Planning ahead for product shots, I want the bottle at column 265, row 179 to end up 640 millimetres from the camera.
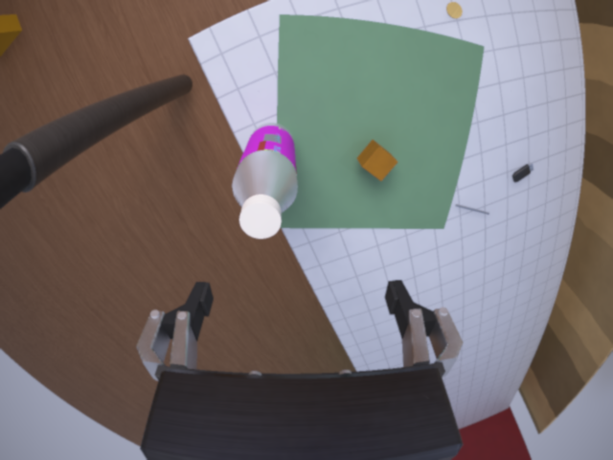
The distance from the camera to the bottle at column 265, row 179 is 235 millimetres.
